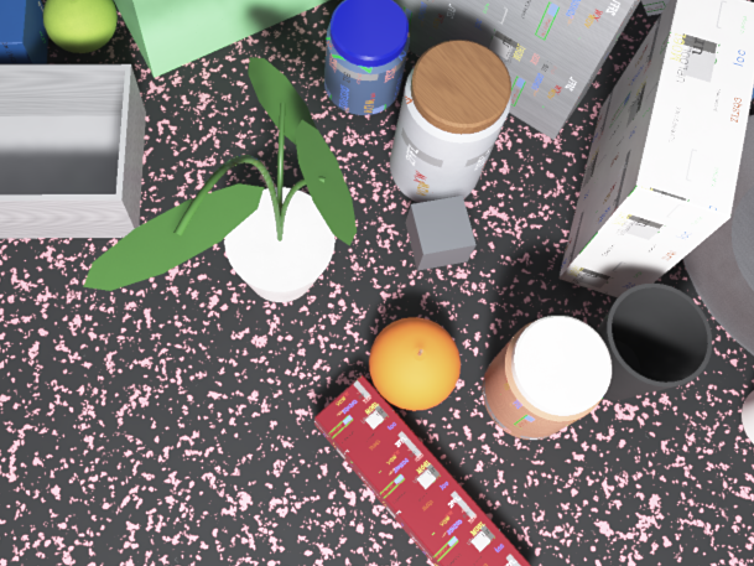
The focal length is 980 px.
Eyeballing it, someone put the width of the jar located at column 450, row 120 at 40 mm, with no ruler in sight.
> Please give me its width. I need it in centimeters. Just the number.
7.1
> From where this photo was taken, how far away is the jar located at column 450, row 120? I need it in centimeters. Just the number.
67.5
